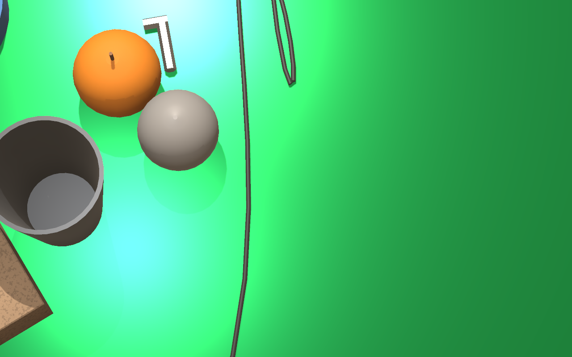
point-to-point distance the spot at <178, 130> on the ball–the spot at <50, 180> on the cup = 4 inches.
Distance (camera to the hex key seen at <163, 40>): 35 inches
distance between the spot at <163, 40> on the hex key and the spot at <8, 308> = 8 inches.
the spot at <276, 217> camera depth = 34 inches.
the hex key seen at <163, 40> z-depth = 35 inches.
